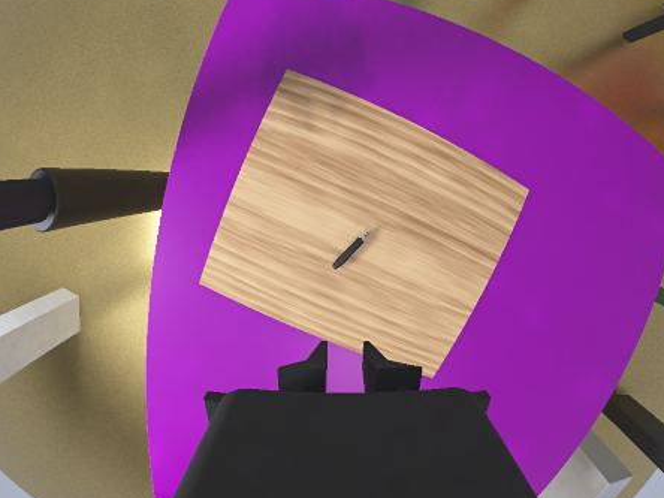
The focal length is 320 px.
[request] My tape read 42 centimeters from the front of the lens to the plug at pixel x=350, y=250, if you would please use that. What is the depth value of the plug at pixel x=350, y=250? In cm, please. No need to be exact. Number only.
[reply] 42
